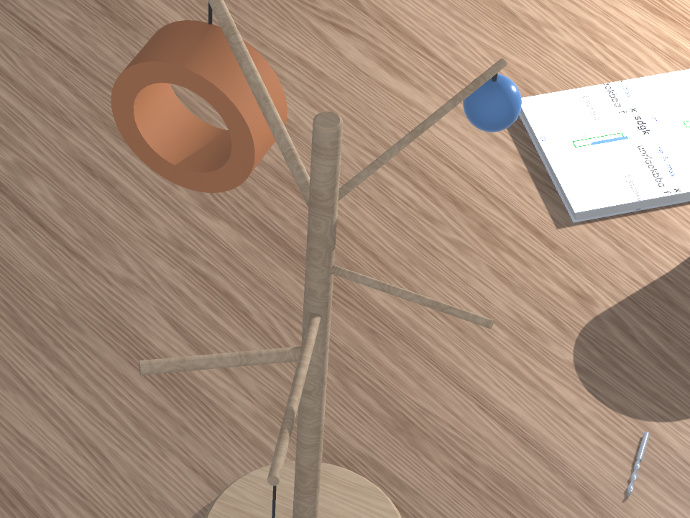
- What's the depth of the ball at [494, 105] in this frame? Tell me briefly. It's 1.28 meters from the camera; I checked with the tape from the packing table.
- The scene depth at the ball at [494, 105] is 1.28 meters.
